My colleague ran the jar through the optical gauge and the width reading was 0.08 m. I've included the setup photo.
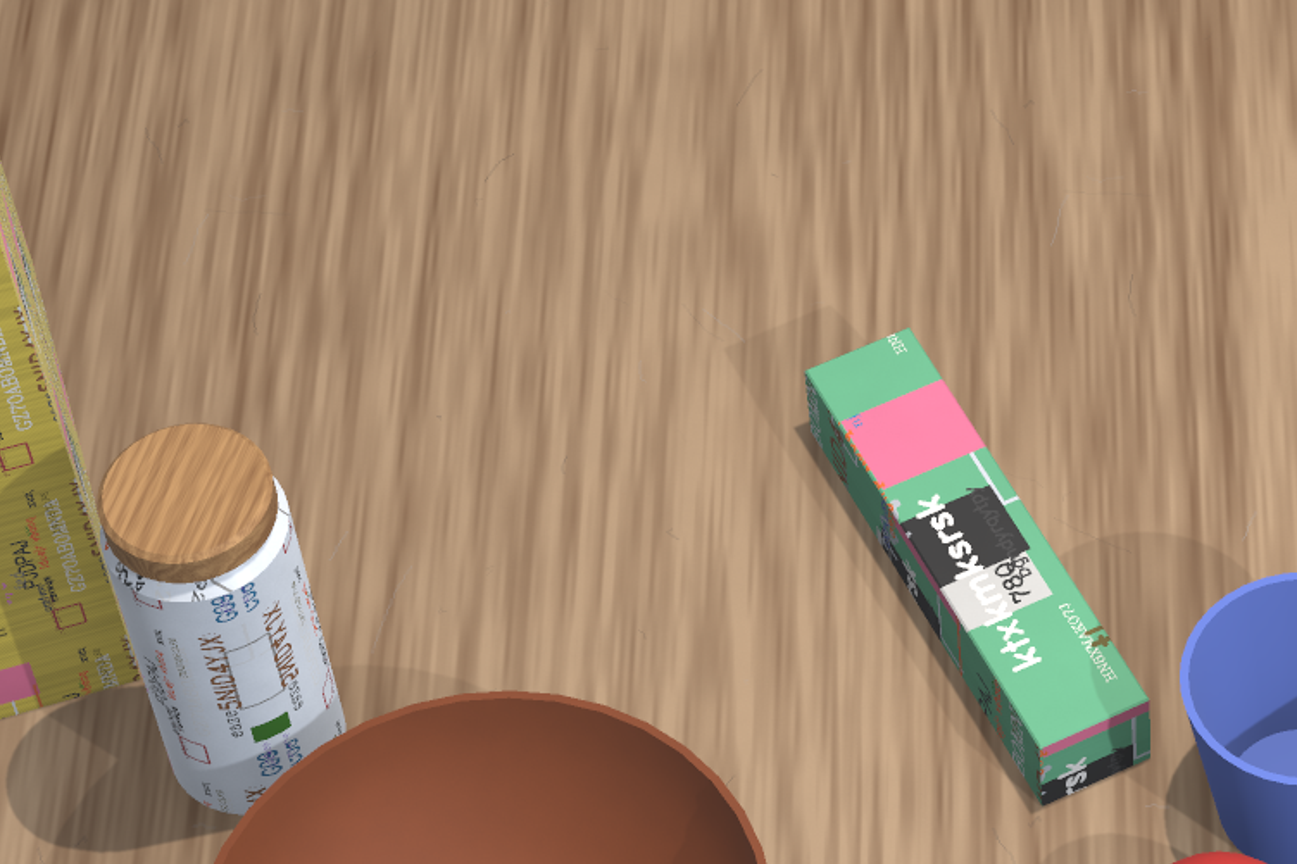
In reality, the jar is 0.08 m wide.
